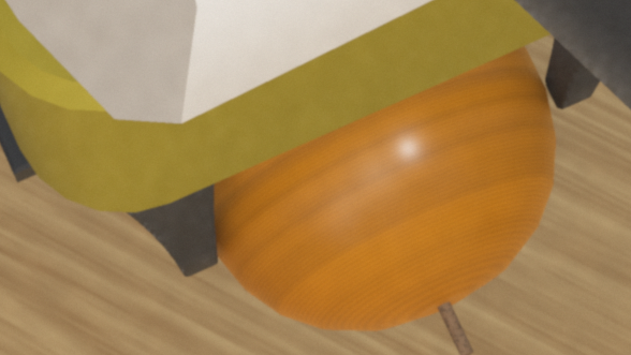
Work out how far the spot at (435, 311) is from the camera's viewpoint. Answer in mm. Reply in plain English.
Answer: It's 549 millimeters away.
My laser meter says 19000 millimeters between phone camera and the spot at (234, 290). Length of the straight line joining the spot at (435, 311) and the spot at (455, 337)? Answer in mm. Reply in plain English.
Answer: Around 8 millimeters, point to point.
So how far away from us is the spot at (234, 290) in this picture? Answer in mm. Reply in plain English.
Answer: Roughly 722 millimeters. The 19000 millimeters figure must have the wrong number or unit.
